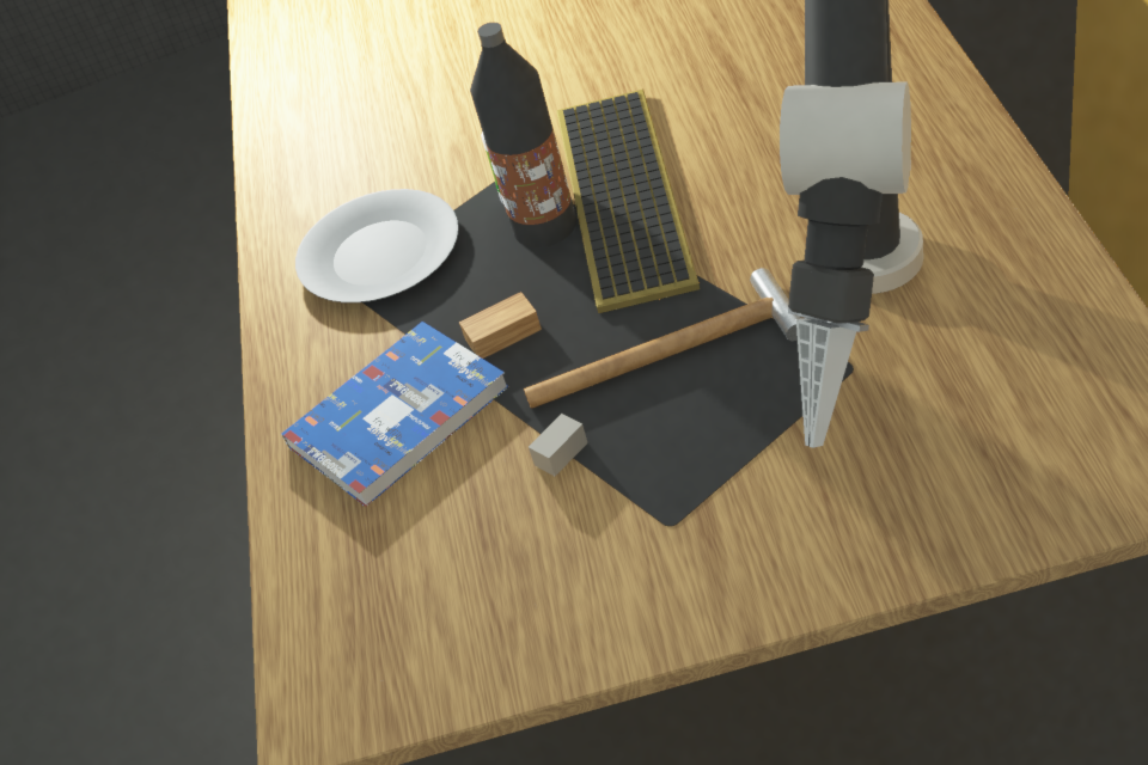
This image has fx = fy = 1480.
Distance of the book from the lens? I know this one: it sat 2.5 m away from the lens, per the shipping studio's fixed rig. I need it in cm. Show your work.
Distance ≈ 250.0 cm (as stated)
Answer: 250.0 cm
